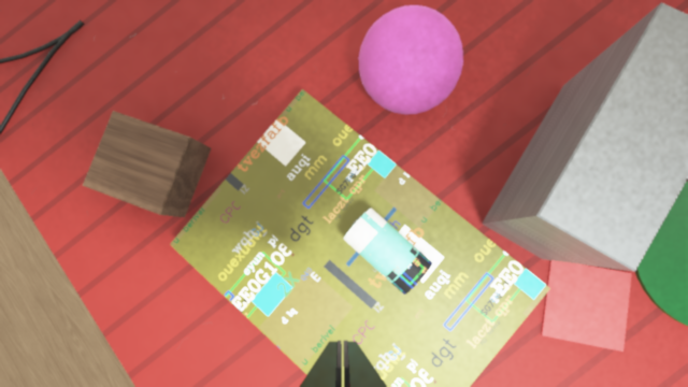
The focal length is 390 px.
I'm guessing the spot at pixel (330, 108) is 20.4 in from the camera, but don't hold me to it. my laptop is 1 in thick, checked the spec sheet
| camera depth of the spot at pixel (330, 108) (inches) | 11.5 |
